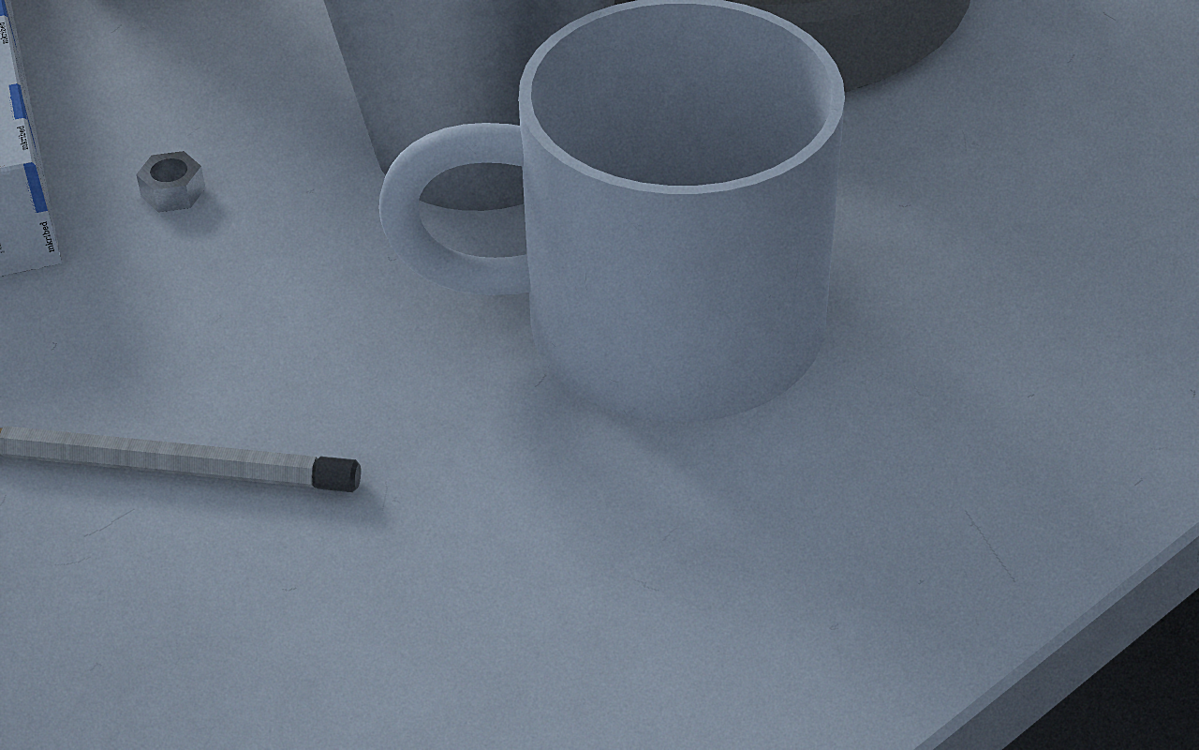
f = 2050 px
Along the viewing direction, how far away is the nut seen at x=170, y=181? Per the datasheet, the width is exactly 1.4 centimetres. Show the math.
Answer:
Actual size = 1.4 cm (given)
Endpoints: (138, 186), (202, 177)
Size in pixels = √((202 − 138)² + (186 − 177)²) = 65 px
Distance = focal length × actual size / size in pixels = 2050 × 1.4 / 65 = 44.2 cm
